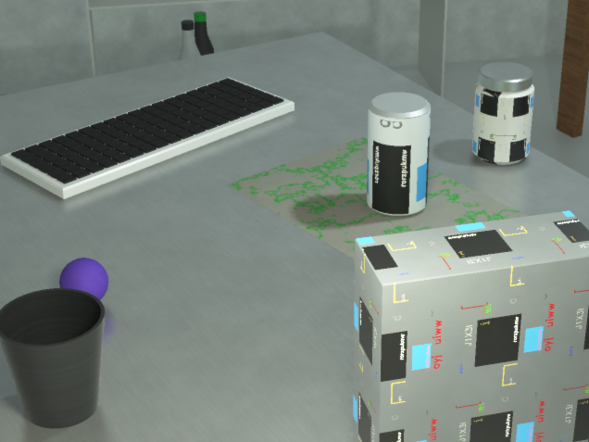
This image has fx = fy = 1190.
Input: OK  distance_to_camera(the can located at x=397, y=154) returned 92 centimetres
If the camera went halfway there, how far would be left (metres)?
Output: 0.46 metres.
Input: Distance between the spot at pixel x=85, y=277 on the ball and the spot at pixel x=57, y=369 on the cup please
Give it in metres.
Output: Roughly 0.138 metres.
